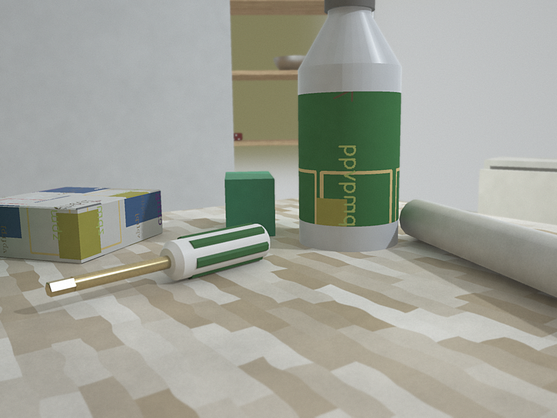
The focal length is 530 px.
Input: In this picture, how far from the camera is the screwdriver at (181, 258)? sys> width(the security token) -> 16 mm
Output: The distance between the lens and the screwdriver at (181, 258) is 244 mm.
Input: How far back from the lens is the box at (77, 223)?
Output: Measured from the camera, the box at (77, 223) is 282 mm away.
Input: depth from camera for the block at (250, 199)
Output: The distance from the camera to the block at (250, 199) is 346 mm.
